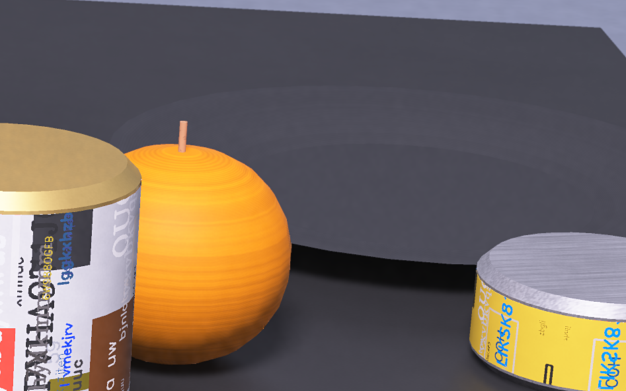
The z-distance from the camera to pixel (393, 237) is 101.2cm.
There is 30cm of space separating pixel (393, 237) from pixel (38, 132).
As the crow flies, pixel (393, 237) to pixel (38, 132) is 30cm.
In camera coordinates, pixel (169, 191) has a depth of 82.4cm.
